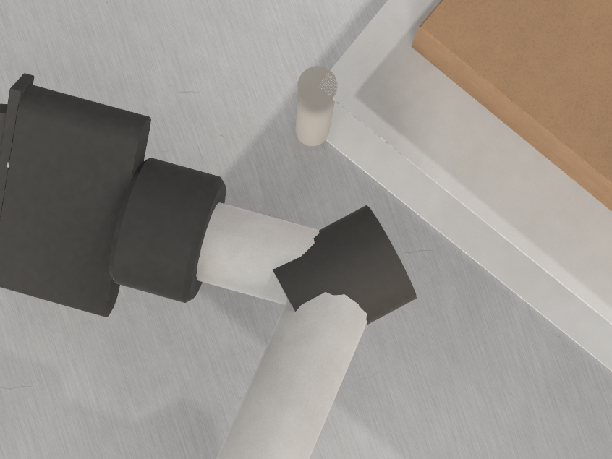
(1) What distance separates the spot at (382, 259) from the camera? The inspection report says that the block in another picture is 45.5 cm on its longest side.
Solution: 102.2 cm
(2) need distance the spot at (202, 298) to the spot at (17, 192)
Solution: 25.3 cm
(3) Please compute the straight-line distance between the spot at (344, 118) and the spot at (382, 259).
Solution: 27.3 cm
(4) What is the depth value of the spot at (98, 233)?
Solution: 105 cm
